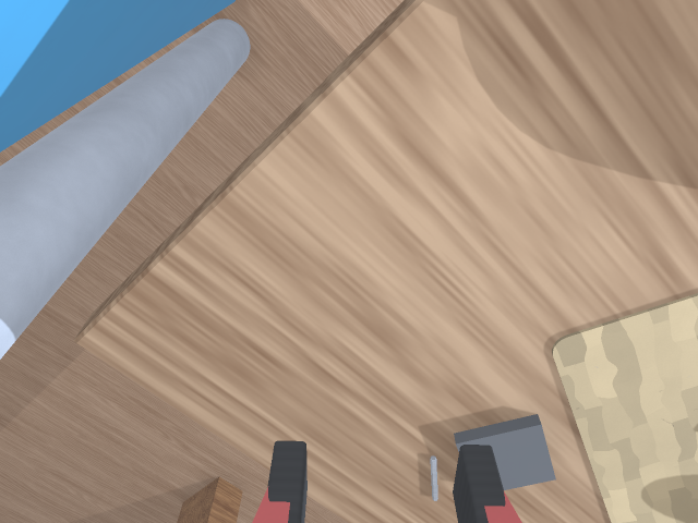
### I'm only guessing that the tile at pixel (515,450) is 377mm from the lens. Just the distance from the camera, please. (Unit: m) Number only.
0.327

